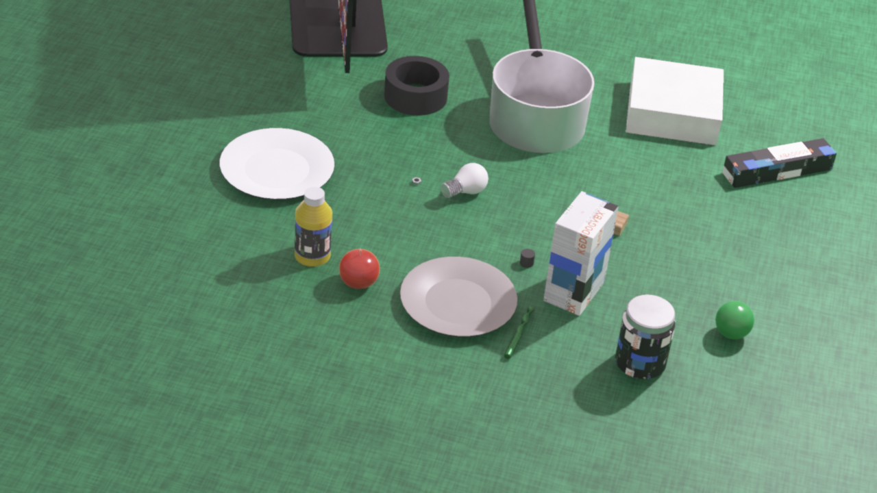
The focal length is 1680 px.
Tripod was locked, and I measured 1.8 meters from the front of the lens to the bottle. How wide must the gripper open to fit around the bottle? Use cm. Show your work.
Depth ≈ 180.0 cm (given)
Edges: (295, 226), (331, 227)
Apparent size = sqrt((331 - 295)^2 + (227 - 226)^2) = 36 px
Real size = depth * apparent size / focal length = 180.0 * 36 / 1680 = 3.9 cm
